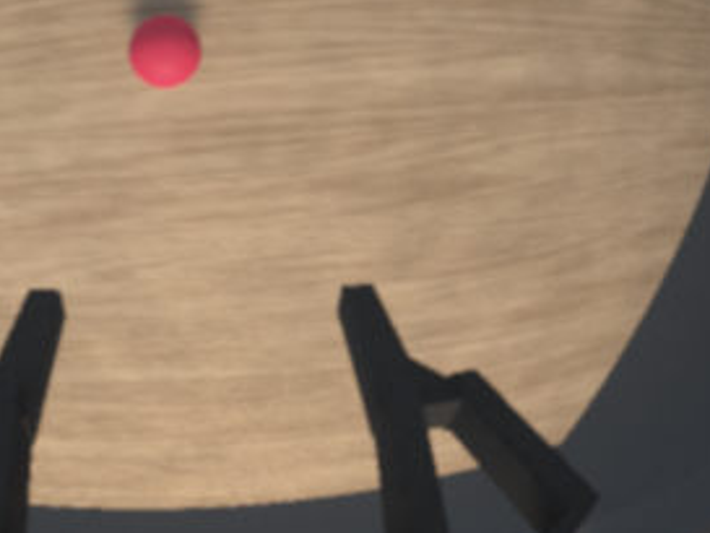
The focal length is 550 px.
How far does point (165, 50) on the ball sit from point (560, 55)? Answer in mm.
265 mm.
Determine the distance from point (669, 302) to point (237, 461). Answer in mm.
2146 mm.
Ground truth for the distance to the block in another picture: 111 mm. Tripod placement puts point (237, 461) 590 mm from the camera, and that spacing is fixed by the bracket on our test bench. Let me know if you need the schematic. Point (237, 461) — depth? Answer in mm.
590 mm.
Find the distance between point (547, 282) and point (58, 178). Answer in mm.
424 mm.
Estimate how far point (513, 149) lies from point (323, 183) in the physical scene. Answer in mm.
143 mm.
